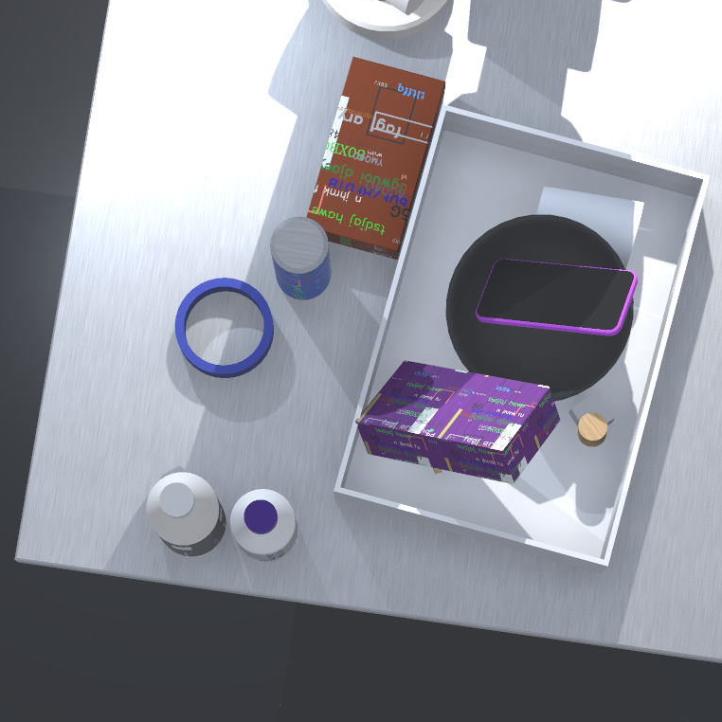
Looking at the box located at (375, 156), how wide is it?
My estimate is 0.09 m.
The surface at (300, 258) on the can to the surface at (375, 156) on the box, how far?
My estimate is 0.17 m.
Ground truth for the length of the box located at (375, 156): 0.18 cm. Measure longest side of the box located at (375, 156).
0.18 cm can't be right. It looks like about 0.18 m.
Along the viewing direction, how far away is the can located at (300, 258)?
The can located at (300, 258) sits about 2.39 m away.
